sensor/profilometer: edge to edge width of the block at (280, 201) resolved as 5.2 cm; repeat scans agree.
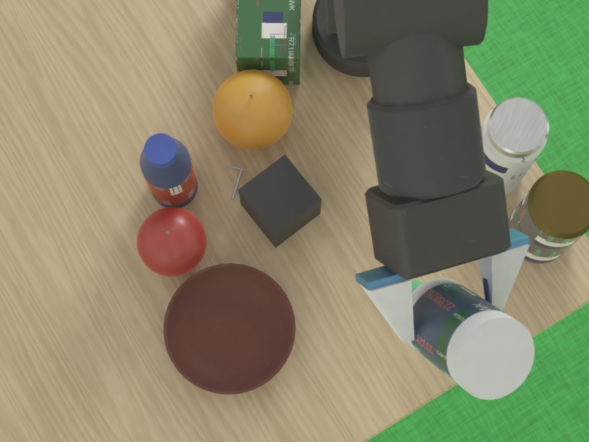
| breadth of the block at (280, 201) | 5.2 cm |
